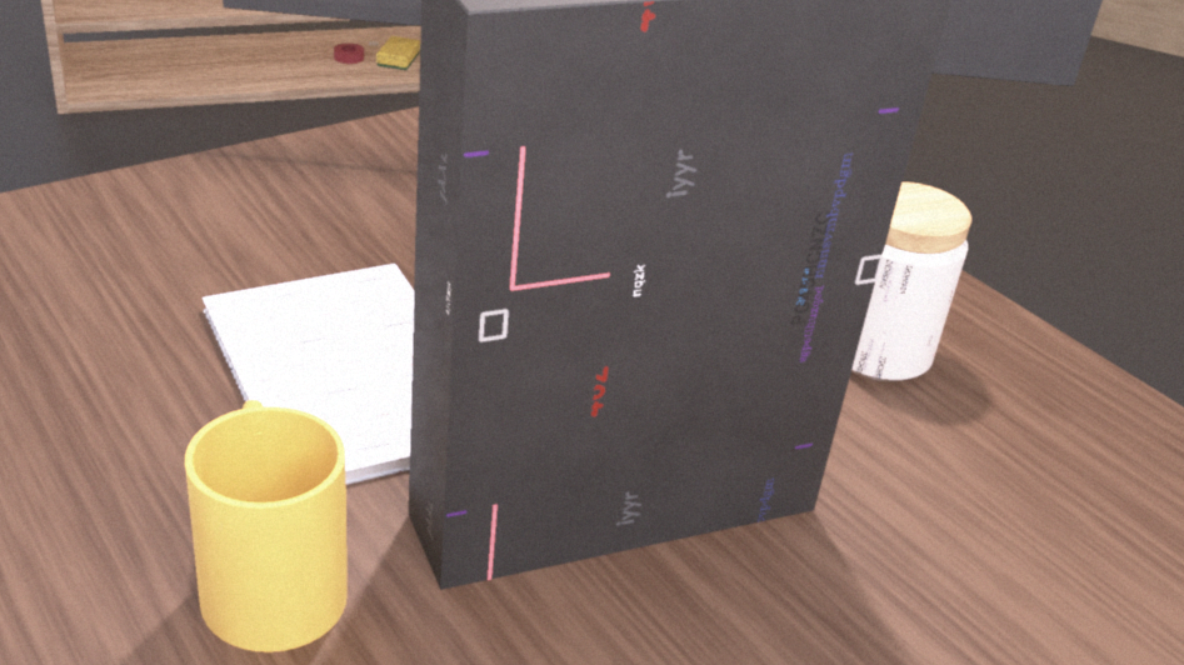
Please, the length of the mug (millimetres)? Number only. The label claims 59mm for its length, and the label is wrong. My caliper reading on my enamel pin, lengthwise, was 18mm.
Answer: 110
